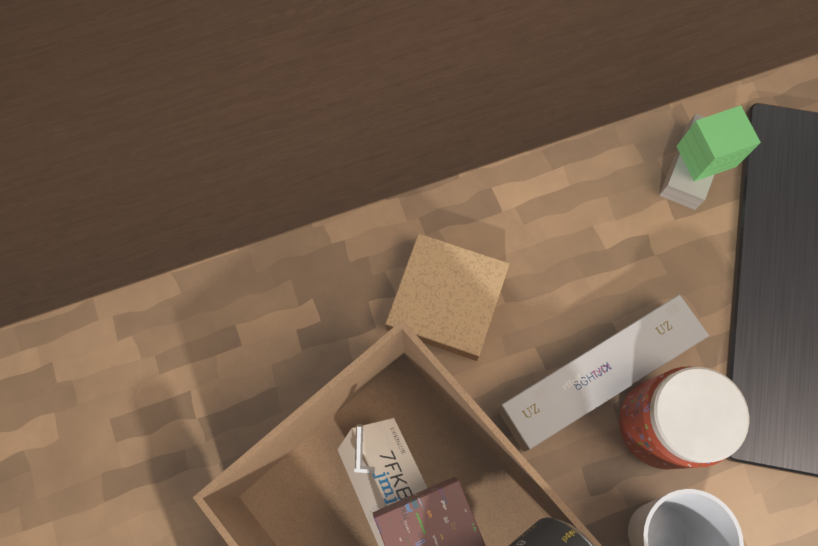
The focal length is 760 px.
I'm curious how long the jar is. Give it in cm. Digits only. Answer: 11
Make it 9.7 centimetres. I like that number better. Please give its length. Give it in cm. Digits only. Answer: 11
